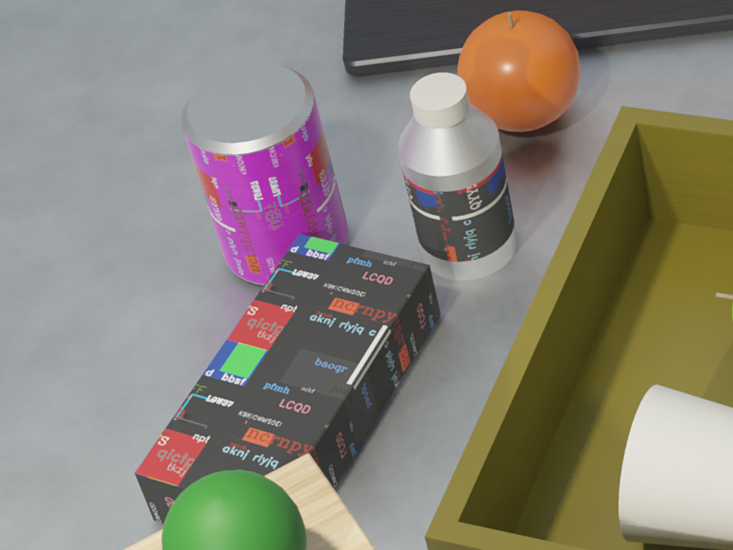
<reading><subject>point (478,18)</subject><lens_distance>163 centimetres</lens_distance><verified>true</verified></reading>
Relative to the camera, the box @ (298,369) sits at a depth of 135 centimetres.
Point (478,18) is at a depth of 163 centimetres.
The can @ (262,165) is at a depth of 140 centimetres.
